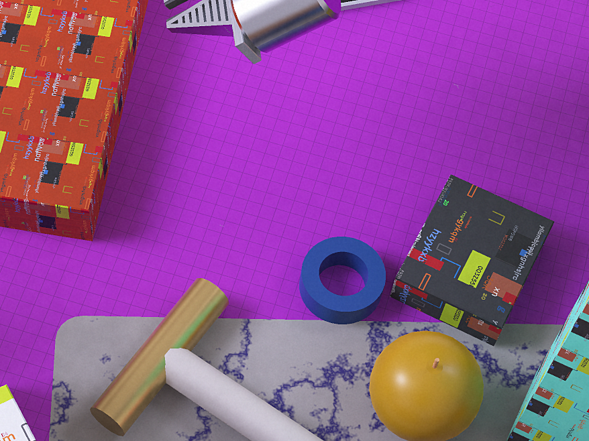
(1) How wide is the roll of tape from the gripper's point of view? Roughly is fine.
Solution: 2 inches
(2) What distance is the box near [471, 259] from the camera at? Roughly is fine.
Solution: 37 inches
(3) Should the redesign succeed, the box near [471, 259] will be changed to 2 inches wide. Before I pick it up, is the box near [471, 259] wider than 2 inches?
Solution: yep
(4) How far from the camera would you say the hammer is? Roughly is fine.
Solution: 35 inches
